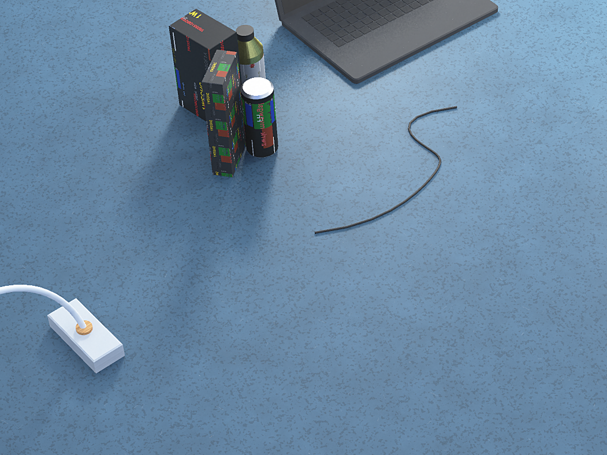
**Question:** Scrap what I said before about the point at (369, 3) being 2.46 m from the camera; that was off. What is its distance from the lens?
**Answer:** About 2.88 m

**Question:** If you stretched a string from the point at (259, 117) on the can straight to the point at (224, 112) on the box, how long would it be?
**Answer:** About 0.08 m

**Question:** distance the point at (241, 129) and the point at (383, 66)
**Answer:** About 0.31 m

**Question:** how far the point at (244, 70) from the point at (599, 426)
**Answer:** About 0.89 m

